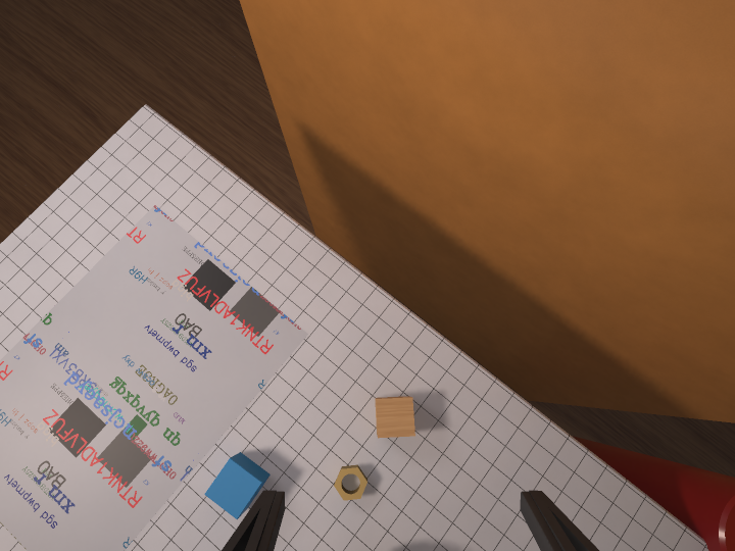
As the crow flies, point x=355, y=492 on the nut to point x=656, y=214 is 34 centimeters.
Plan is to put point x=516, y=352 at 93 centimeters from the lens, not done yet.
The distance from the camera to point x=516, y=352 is 95 centimeters.
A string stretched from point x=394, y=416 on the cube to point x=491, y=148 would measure 26.6 centimeters.
